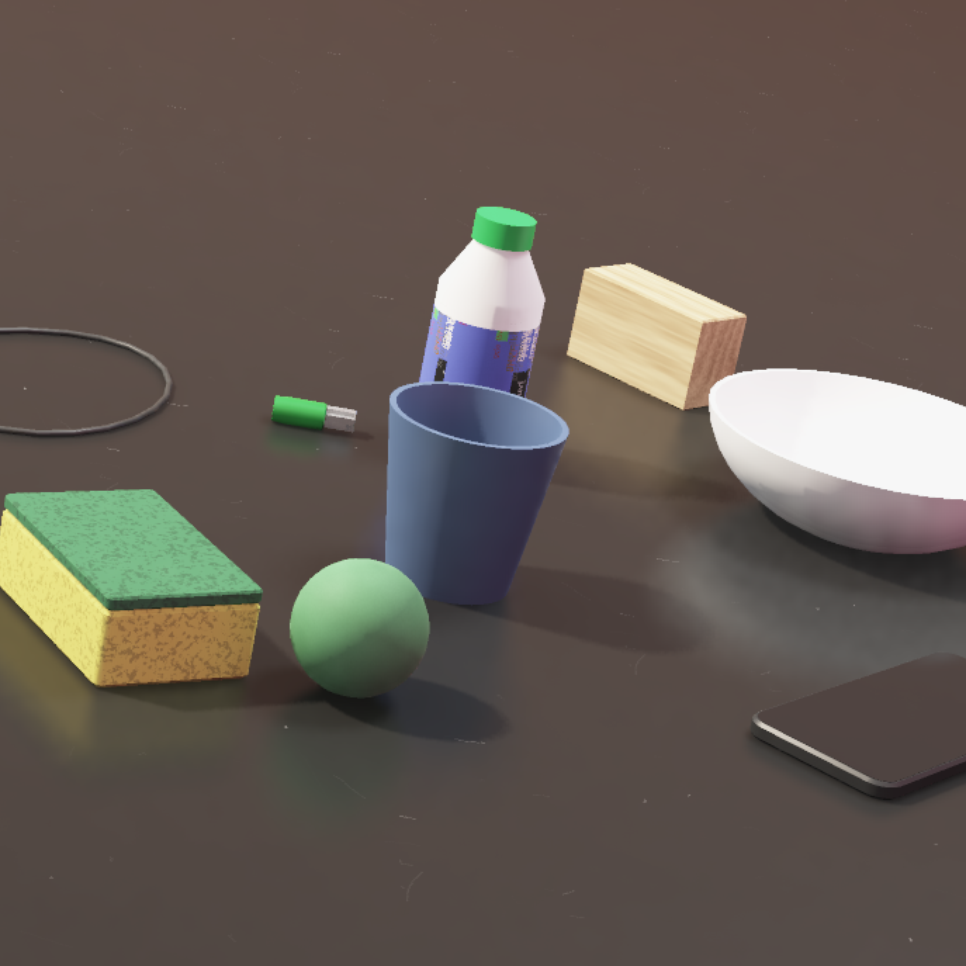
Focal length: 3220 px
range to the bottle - 1.57 metres
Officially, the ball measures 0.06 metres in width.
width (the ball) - 0.06 metres
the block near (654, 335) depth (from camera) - 1.9 metres
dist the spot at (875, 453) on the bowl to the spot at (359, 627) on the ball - 0.52 metres
